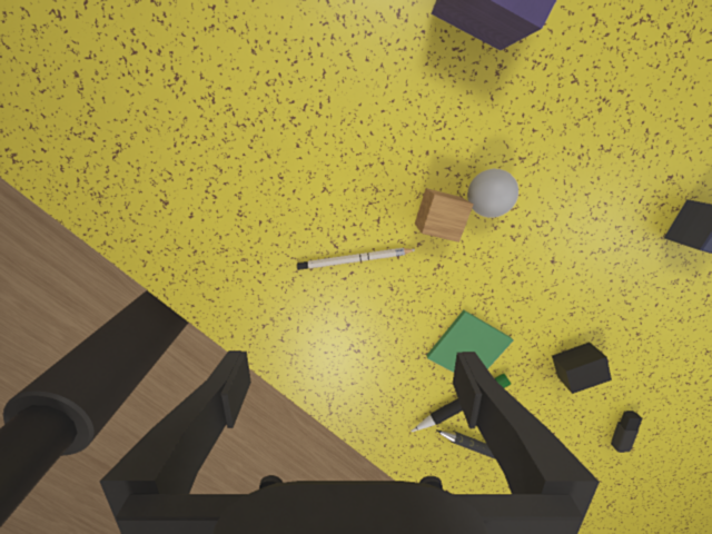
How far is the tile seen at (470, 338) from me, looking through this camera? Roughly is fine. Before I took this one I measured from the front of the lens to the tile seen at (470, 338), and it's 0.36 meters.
0.36 meters

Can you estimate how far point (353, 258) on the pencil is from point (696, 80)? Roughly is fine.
0.32 meters

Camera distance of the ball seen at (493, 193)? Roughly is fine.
0.27 meters

